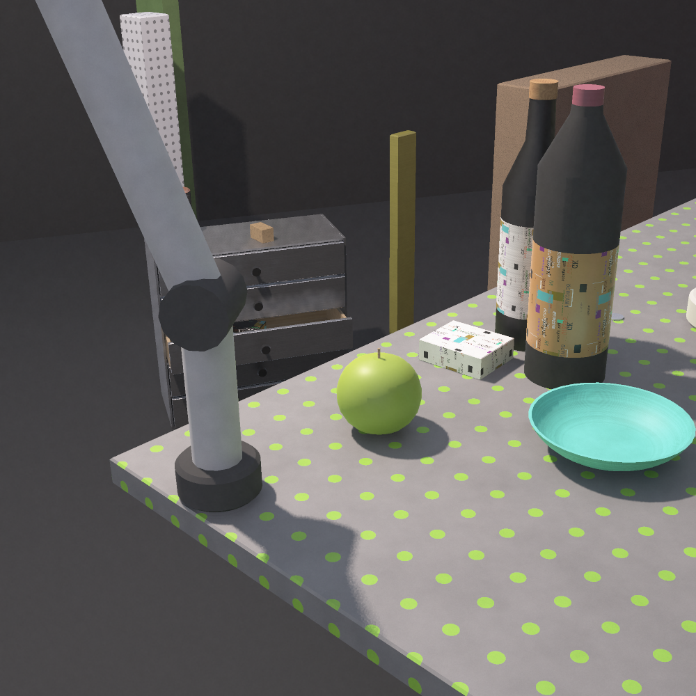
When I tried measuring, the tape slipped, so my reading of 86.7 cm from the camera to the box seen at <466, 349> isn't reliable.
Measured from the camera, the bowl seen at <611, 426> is 95.6 cm away.
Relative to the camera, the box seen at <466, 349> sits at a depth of 106.9 cm.
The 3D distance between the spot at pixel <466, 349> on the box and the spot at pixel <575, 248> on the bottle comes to 17.4 cm.
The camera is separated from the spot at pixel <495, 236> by 249.7 cm.
